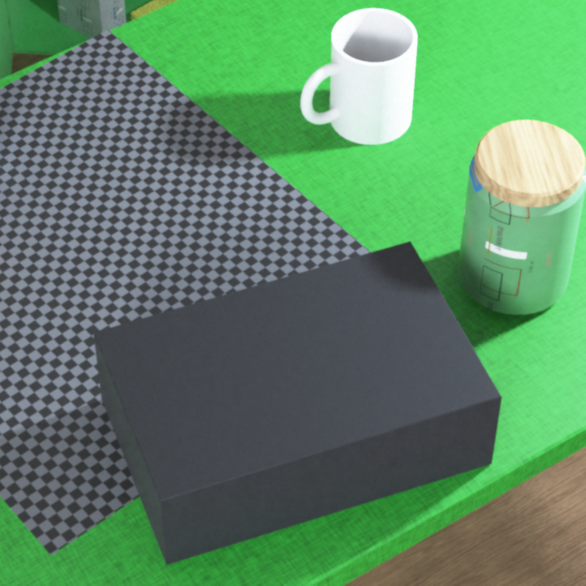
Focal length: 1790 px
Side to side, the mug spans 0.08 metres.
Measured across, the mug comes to 0.08 metres.
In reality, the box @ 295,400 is 0.18 metres wide.
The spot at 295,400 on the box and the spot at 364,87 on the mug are 0.35 metres apart.
